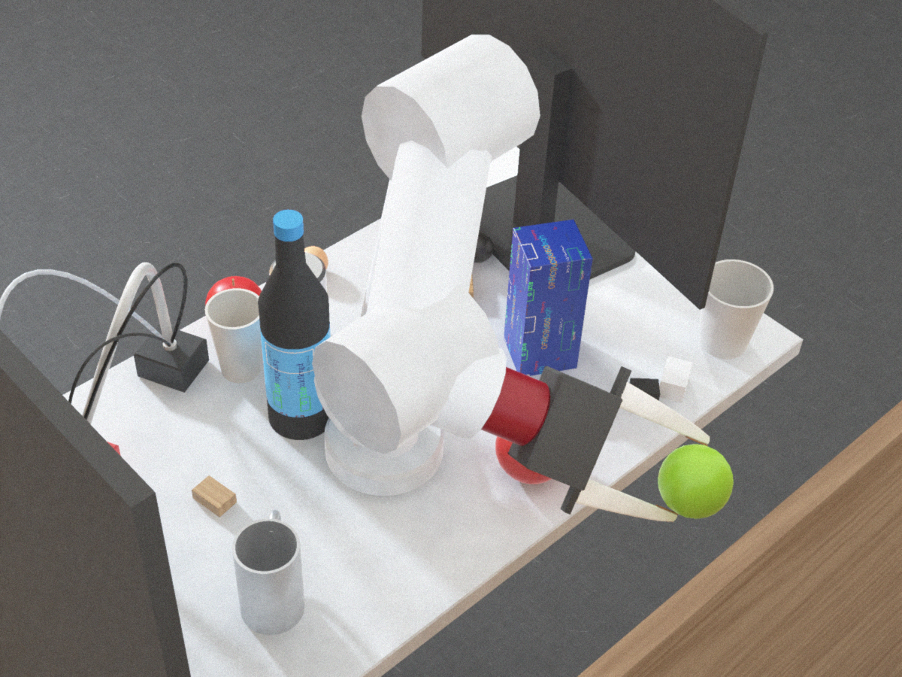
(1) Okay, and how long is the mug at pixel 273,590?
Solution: About 0.12 m
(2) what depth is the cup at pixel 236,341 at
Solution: About 1.58 m
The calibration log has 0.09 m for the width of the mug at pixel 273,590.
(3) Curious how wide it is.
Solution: 0.09 m
